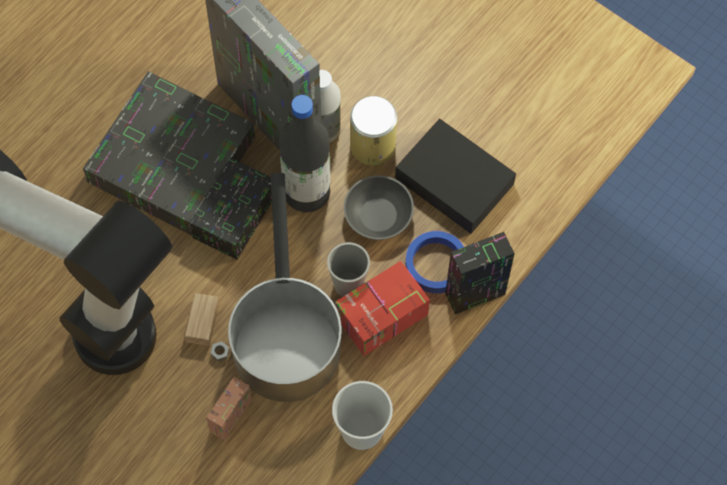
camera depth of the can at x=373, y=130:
2.72 m
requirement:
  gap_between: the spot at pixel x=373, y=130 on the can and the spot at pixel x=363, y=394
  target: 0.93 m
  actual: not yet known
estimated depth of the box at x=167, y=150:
2.77 m
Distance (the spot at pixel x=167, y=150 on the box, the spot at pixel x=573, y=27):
0.72 m
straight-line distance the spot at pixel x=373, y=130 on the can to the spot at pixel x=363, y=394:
0.42 m
